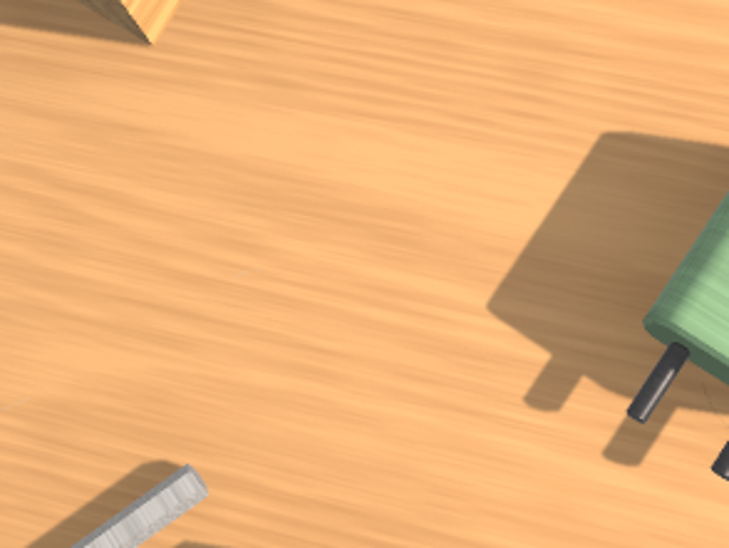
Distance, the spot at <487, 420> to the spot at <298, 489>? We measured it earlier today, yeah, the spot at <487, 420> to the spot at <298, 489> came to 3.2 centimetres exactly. 3.2 centimetres.
